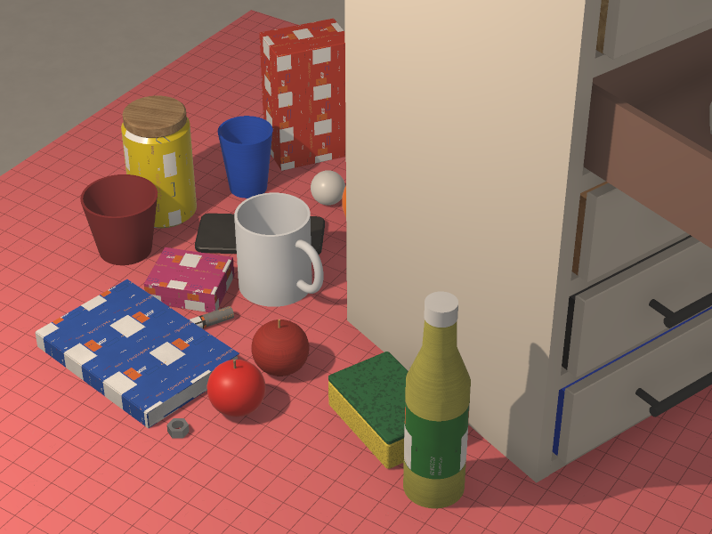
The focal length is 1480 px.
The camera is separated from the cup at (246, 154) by 1.79 metres.
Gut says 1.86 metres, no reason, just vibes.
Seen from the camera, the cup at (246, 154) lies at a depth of 1.79 metres.
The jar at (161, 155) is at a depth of 1.72 metres.
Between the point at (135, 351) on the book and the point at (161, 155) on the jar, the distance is 0.26 metres.
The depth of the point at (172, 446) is 1.5 metres.
